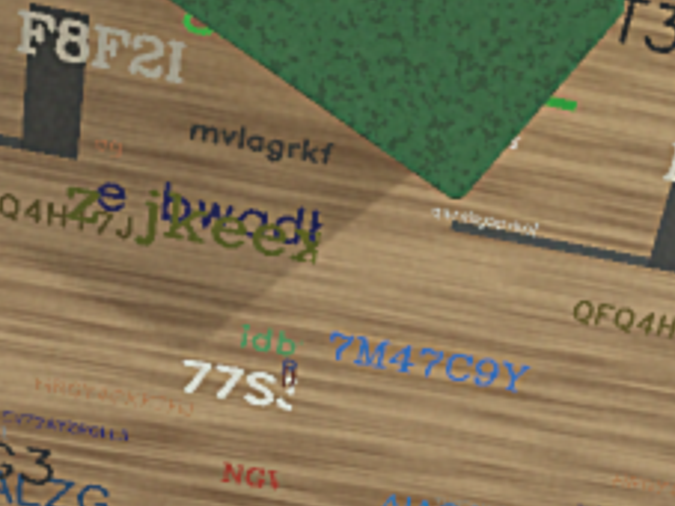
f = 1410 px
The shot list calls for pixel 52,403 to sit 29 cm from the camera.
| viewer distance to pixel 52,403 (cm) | 39 |
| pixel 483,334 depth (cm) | 36 |
